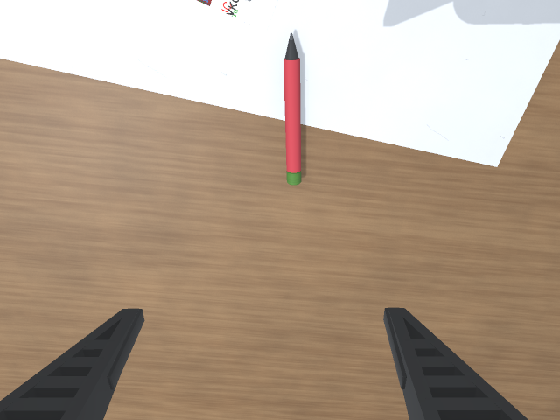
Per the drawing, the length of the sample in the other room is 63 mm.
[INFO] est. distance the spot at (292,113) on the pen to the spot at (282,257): 127 mm
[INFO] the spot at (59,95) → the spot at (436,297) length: 335 mm
